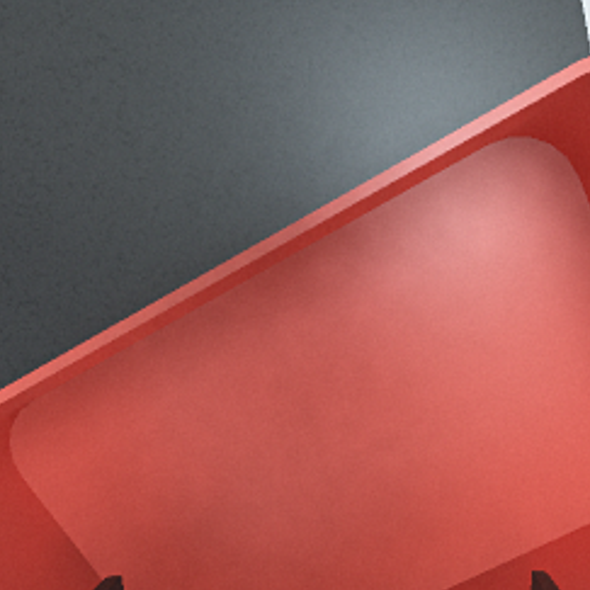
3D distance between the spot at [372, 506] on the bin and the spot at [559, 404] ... 73 millimetres
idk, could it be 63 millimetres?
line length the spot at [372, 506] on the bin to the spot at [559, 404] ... 73 millimetres
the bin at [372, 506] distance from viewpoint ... 197 millimetres
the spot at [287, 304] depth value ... 194 millimetres
